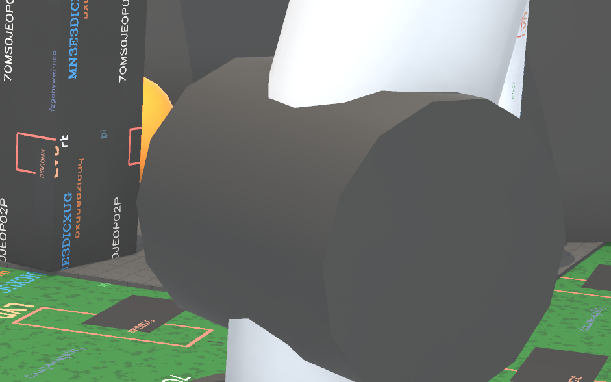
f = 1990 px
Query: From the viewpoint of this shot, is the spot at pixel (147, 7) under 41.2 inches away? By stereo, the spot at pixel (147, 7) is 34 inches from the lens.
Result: Yes.
